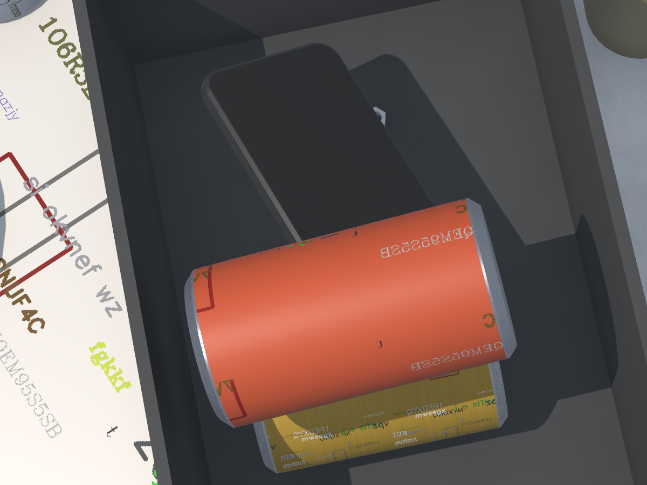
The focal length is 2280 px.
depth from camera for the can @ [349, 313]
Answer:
roughly 88.1 cm
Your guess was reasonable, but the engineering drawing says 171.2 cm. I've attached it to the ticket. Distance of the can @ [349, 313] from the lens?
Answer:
171.2 cm
